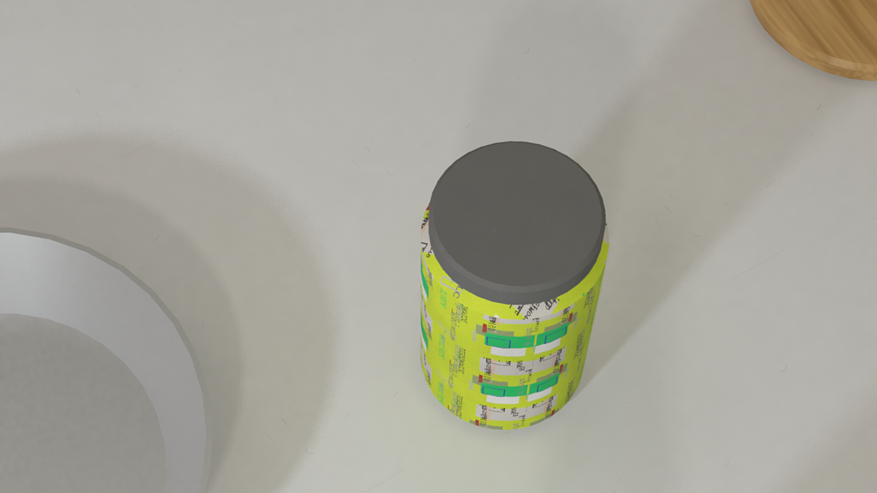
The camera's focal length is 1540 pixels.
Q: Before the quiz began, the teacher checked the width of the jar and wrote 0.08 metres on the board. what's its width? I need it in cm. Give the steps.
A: True span ≈ 8.0 cm (your figure)
No estimate is needed, so the answer is 8.0 cm.
